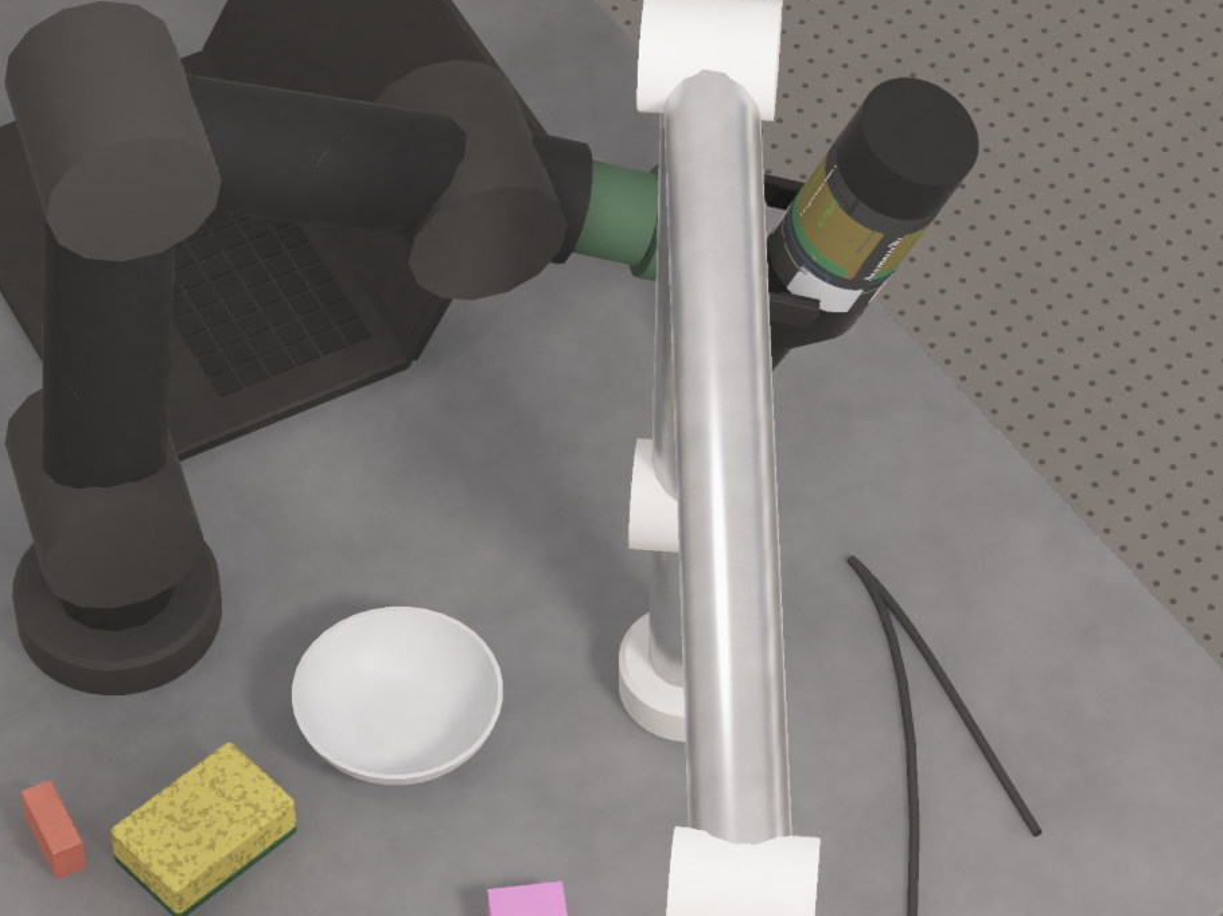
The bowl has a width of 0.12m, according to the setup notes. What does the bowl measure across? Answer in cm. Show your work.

Physical span ≈ 12.0 cm, as given
There's nothing to calculate: the width is 12.0 cm.
